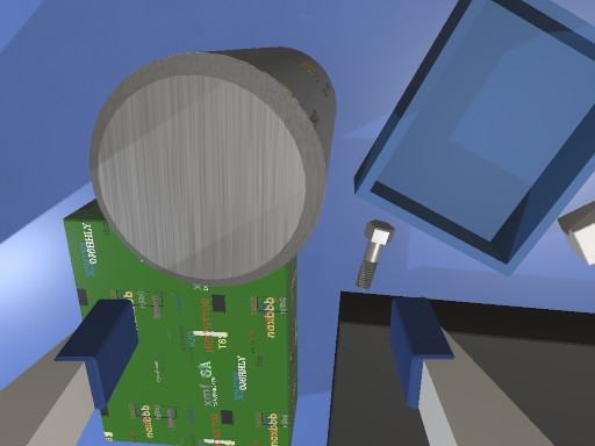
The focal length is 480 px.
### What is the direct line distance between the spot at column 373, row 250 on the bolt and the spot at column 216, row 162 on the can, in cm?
15cm

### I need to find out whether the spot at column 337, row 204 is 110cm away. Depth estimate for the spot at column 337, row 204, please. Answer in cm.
24.1cm

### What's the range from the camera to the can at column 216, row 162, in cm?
9.9cm

